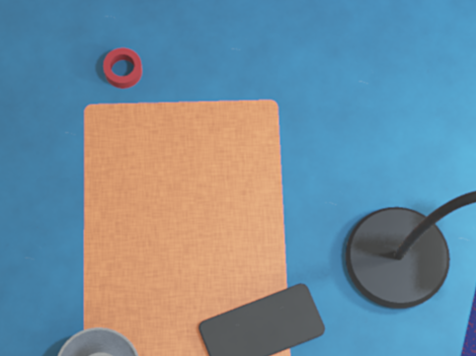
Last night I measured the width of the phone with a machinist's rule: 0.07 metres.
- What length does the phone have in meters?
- 0.15 metres.
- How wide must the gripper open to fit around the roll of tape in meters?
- 0.05 metres.
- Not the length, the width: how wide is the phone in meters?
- 0.07 metres.
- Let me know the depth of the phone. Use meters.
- 1.43 metres.
